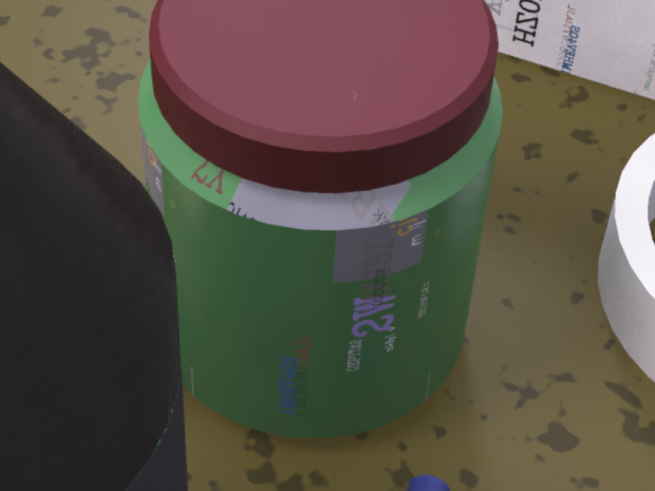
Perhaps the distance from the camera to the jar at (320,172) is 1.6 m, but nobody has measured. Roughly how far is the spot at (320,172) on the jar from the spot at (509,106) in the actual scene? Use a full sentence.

A string stretched from the spot at (320,172) on the jar to the spot at (509,106) would measure 0.157 m.

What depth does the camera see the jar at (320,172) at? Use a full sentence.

Measured from the camera, the jar at (320,172) is 0.267 m away.

